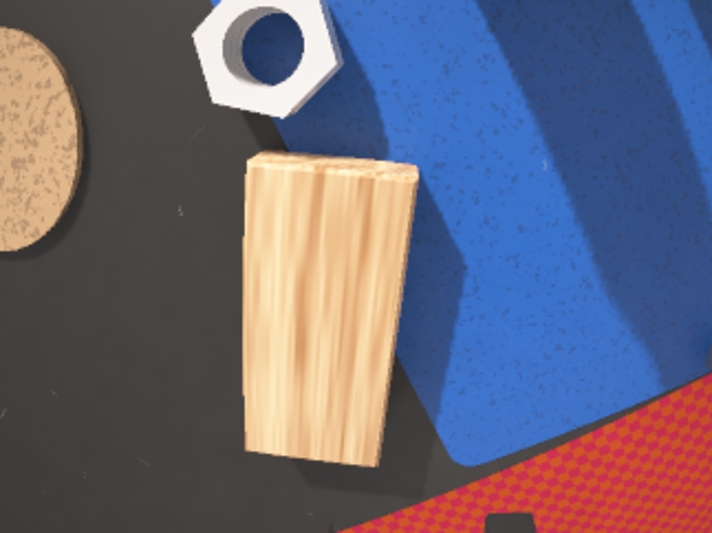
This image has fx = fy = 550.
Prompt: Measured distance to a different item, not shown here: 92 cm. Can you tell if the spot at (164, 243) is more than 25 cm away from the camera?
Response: no

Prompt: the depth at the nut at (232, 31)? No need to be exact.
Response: approximately 16 cm

